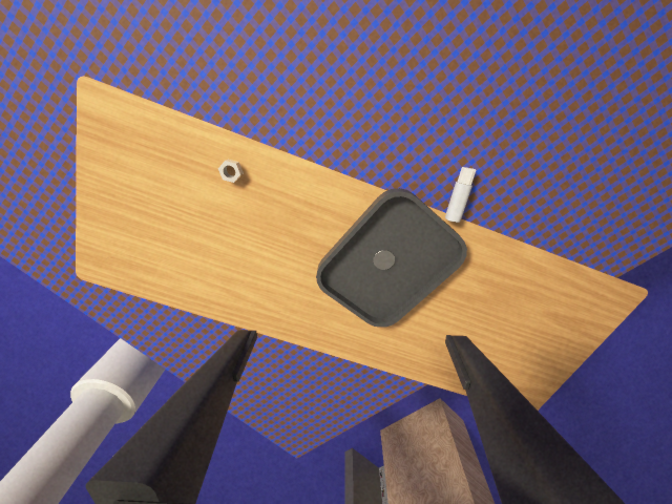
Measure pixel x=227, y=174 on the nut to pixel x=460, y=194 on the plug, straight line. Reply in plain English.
Measured in 3D, the distance from pixel x=227, y=174 on the nut to pixel x=460, y=194 on the plug is 0.234 m.
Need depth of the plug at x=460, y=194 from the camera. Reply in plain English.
The distance between the lens and the plug at x=460, y=194 is 0.304 m.
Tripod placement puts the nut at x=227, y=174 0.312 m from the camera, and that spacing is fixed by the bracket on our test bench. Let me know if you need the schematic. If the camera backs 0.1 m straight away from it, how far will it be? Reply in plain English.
That would be 0.412 m.
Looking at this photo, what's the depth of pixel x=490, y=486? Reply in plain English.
The range from the camera to pixel x=490, y=486 is 1.83 m.
